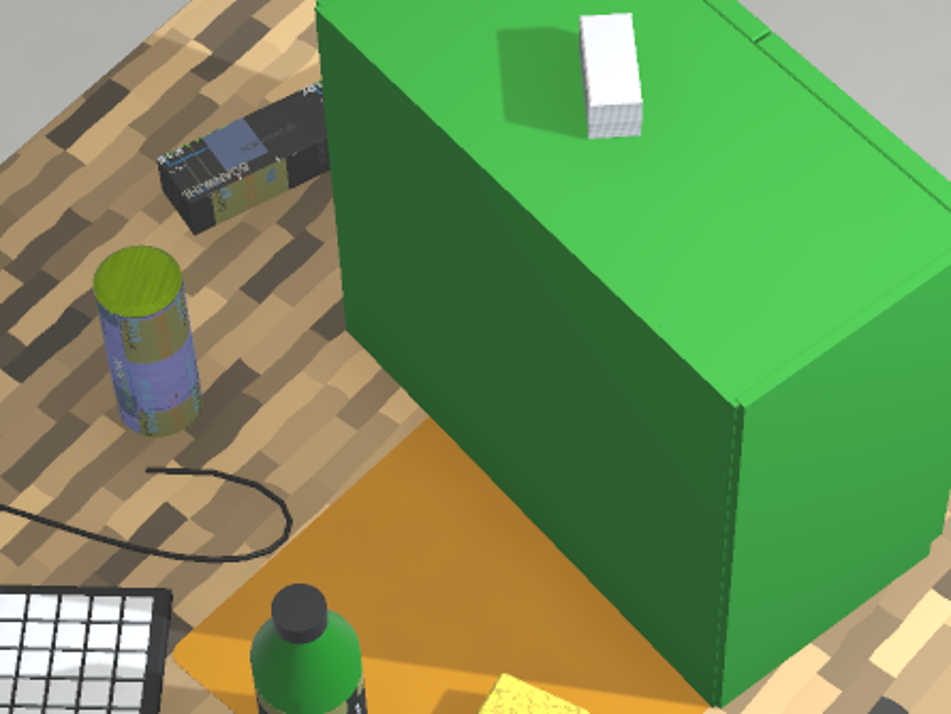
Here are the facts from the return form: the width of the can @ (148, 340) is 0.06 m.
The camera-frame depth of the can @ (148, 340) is 2.06 m.
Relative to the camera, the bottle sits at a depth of 1.87 m.
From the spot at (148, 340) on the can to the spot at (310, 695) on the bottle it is 0.31 m.
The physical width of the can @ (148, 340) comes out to 0.06 m.
